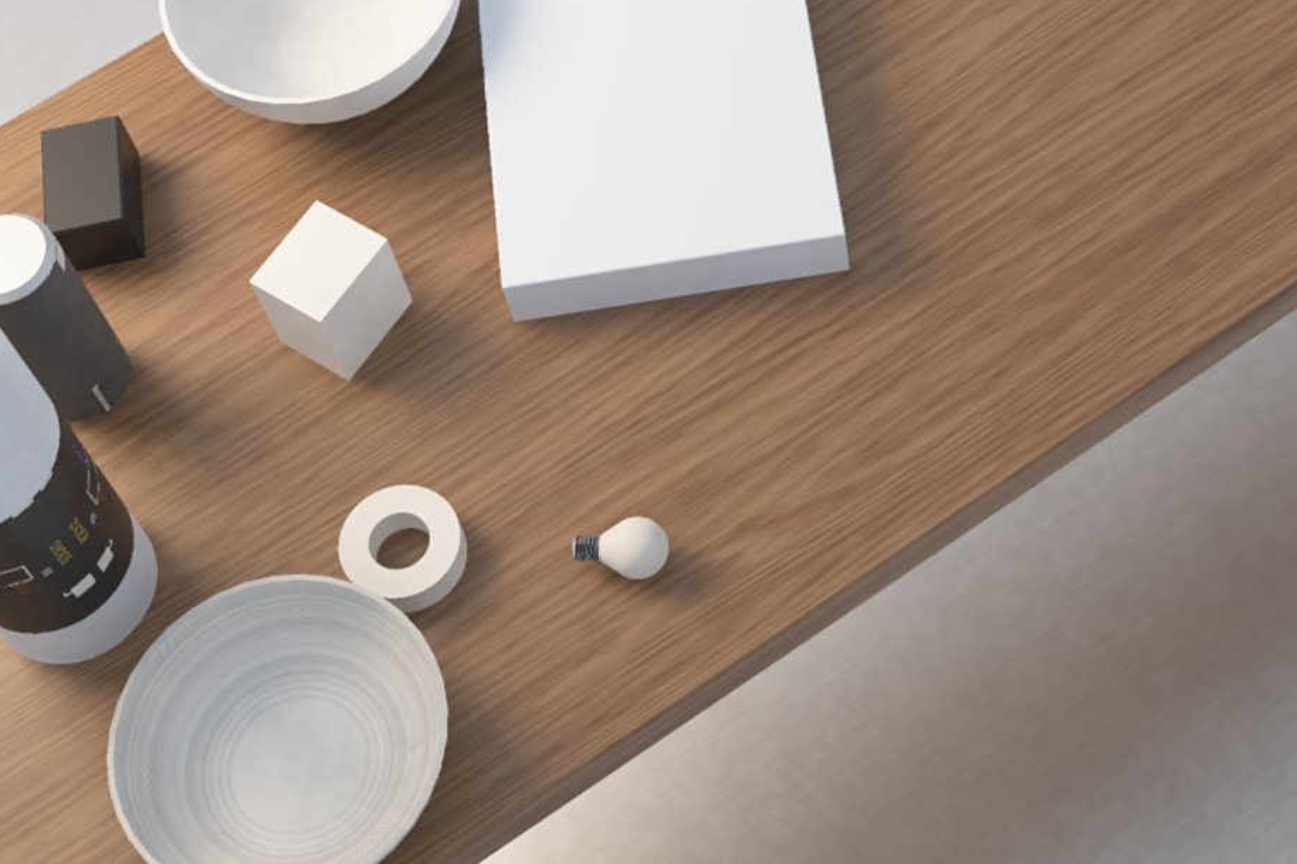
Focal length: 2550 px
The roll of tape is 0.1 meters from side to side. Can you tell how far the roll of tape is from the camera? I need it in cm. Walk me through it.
Real size = 10.0 cm (your figure)
Opposite edges: (350, 512), (460, 577)
Size in the image = √((460 − 350)² + (577 − 512)²) = 128 px
Distance = focal length × real size / size in the image = 2550 × 10.0 / 128 = 199.2 cm
